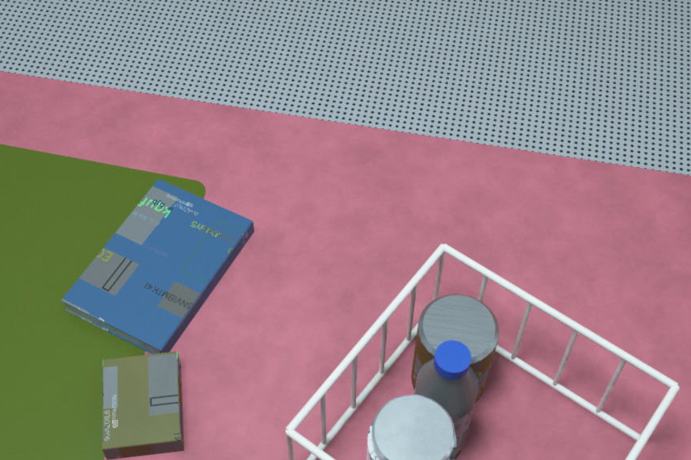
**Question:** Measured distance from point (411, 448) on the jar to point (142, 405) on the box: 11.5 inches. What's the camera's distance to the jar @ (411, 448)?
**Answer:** ~31.4 inches

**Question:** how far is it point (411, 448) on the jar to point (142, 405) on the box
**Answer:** 11.5 inches

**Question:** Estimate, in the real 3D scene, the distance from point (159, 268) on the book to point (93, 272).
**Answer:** ~2.7 inches

